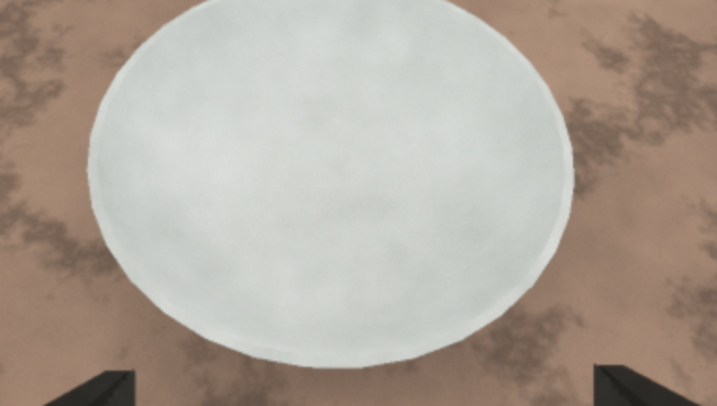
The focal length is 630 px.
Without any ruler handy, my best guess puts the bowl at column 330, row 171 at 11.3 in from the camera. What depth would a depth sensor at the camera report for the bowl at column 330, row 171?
9.9 in
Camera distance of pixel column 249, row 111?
10.2 in
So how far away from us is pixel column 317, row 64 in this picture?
10.6 in
